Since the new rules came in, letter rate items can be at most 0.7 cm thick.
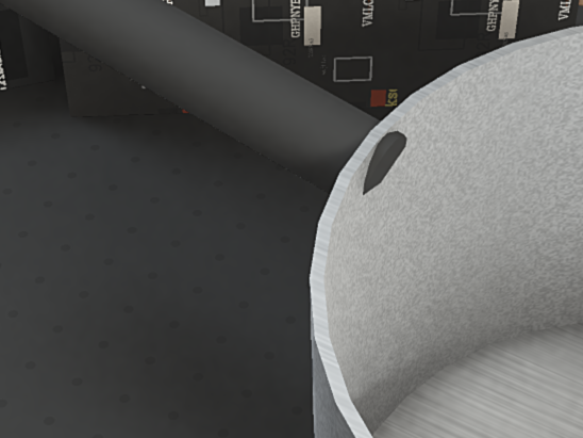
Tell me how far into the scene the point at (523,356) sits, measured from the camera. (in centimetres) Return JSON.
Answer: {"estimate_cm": 43.2}
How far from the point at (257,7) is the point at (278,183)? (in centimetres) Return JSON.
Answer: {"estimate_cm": 6.2}
